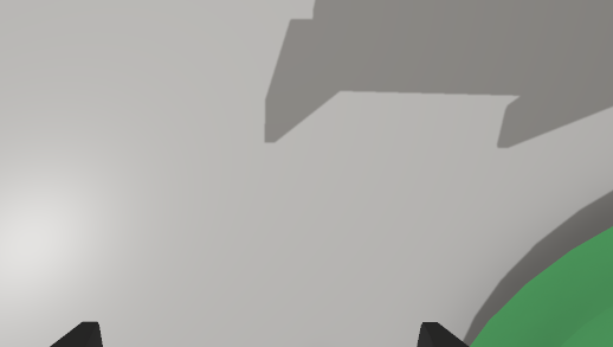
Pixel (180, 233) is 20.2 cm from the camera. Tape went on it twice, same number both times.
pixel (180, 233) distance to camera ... 20.2 cm
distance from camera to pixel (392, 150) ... 19.8 cm
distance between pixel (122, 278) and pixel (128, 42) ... 10.9 cm
